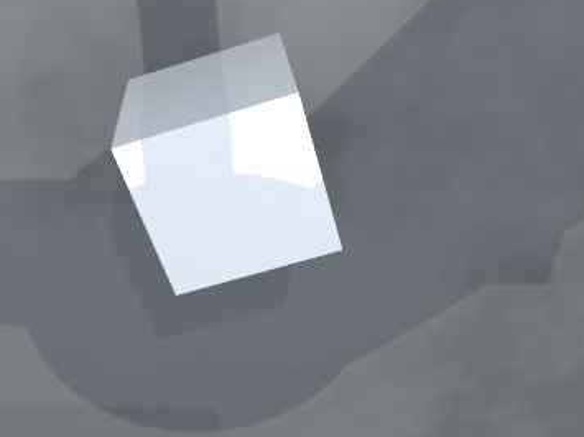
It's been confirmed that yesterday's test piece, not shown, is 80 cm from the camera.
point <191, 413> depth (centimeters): 21
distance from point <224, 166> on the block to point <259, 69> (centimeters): 2
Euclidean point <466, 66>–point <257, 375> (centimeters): 10
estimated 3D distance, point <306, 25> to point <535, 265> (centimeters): 9
